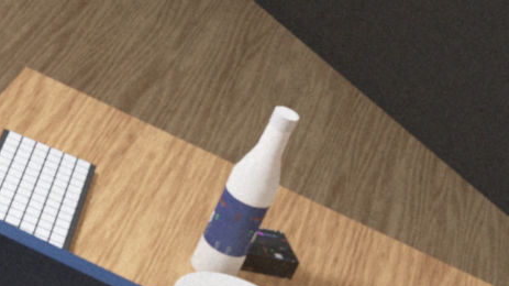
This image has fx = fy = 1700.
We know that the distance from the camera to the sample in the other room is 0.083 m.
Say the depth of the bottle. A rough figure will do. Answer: I'd estimate 2 m.
